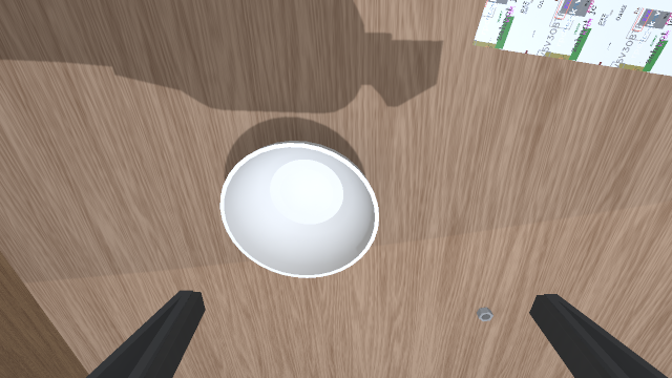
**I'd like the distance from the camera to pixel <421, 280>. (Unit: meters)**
0.302

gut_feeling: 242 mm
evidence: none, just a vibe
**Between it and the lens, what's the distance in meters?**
0.302

